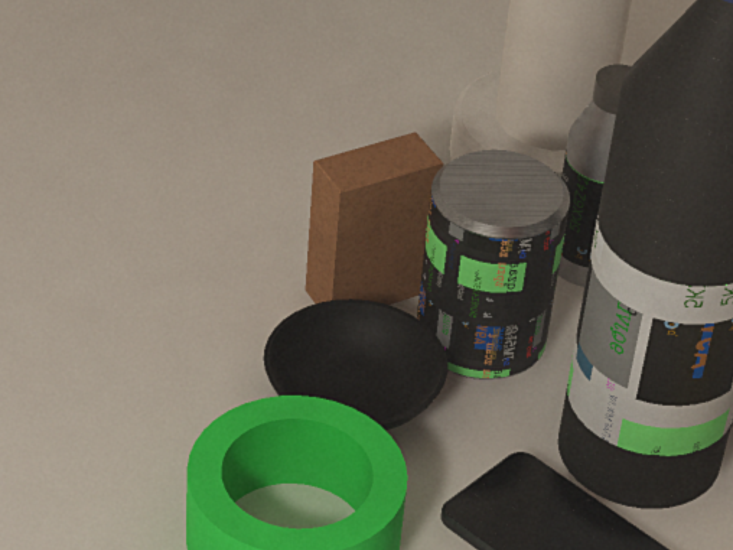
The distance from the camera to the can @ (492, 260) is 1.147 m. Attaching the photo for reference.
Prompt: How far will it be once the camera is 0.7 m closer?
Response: 0.447 m

